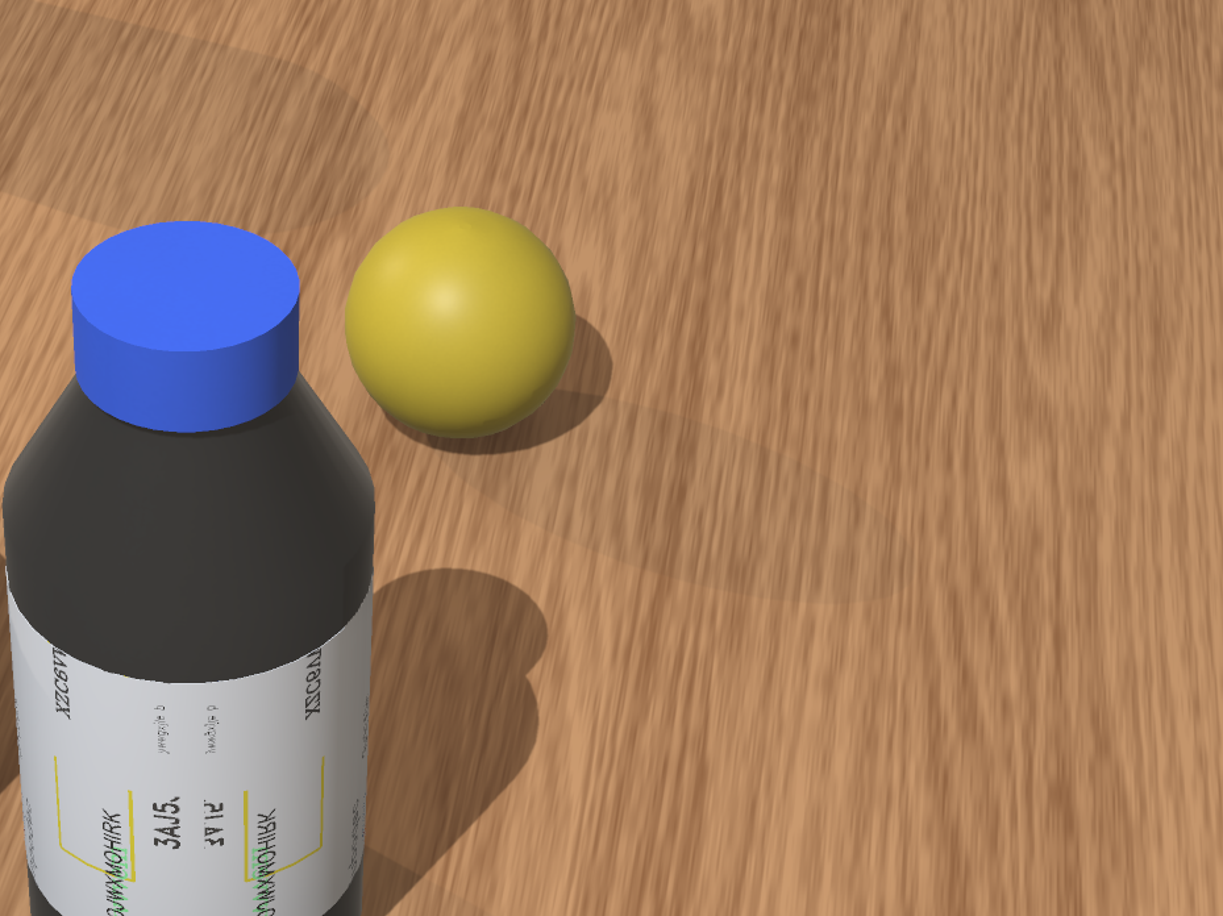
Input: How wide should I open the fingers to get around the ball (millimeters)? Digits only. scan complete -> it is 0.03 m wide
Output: 30
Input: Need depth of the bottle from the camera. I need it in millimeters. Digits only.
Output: 287
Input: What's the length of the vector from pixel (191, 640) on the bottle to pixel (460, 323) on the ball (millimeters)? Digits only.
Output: 106
